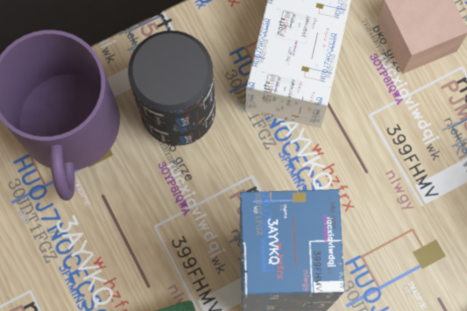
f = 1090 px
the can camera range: 84 centimetres
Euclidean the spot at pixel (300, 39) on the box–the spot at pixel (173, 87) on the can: 12.3 centimetres
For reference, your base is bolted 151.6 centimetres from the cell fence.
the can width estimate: 6.2 centimetres
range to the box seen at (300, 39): 89.9 centimetres
